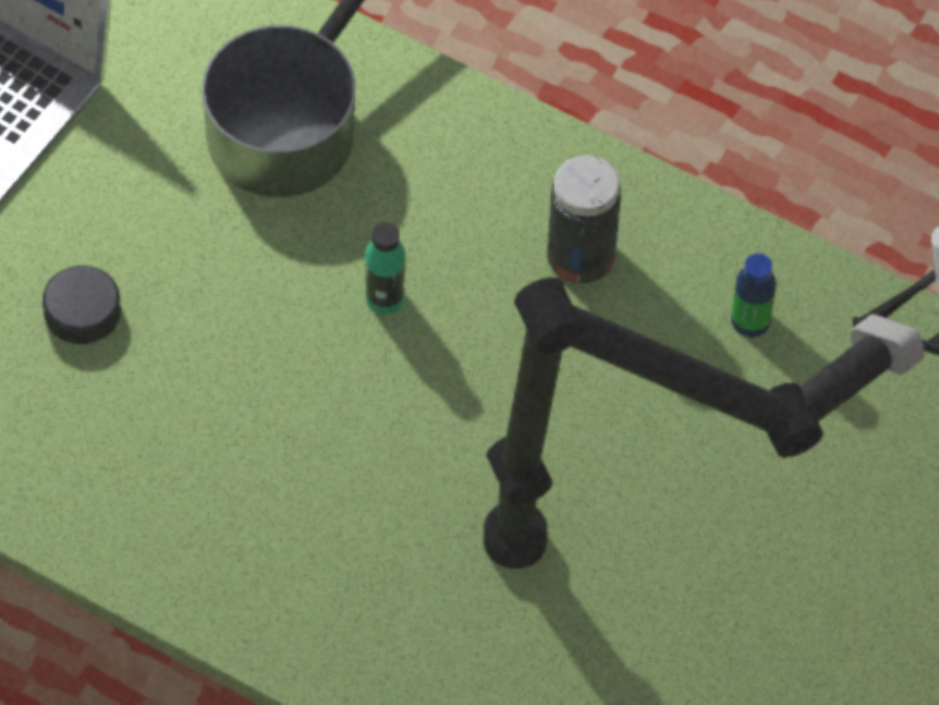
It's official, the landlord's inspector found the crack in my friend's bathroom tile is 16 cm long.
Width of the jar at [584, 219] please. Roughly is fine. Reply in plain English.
Maybe 7 cm.
